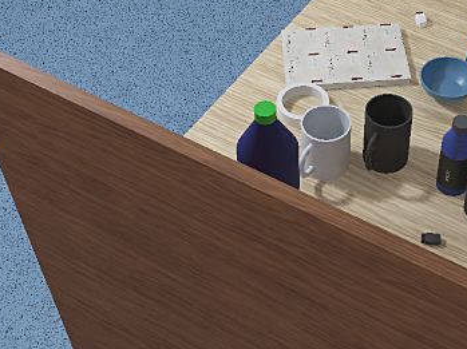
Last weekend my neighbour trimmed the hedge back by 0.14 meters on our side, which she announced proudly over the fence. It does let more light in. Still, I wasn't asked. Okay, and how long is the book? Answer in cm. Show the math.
Depth ≈ 169.5 cm
Endpoints: (284, 61), (404, 53)
Span in the image = √((404 − 284)² + (61 − 53)²) = 120 px
Focal length ≈ 890 px
True span = depth × span in the image ÷ focal length = 169.5 × 120 ÷ 890 = 22.9 cm
